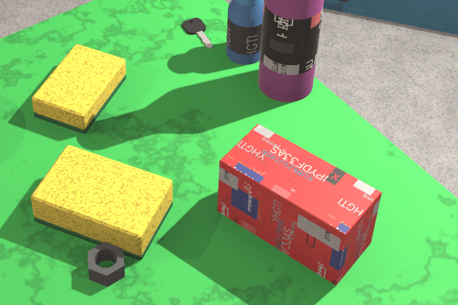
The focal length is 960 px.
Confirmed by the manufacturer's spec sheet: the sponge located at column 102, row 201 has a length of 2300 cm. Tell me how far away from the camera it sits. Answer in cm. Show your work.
2300 cm can't be right, so I'll go by the picture.
True size ≈ 11.9 cm
Endpoints: (43, 178), (162, 222)
Size in the image = √((162 − 43)² + (222 − 178)²) = 127 px
Distance from the camera = focal length × true size ÷ size in the image = 960 × 11.9 ÷ 127 = 90.0 cm
